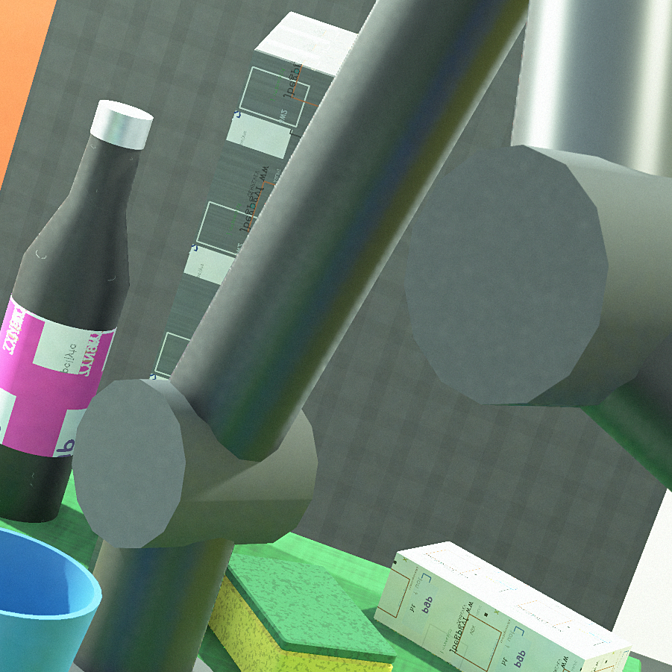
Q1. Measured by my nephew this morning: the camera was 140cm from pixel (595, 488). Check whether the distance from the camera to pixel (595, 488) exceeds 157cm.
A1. No.

